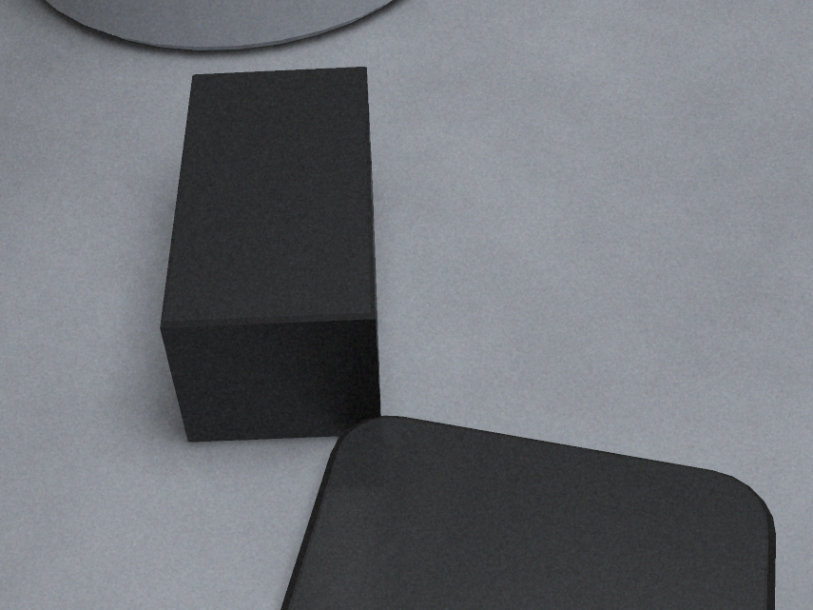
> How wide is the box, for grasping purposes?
3.6cm
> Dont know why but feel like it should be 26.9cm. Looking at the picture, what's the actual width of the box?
3.6cm
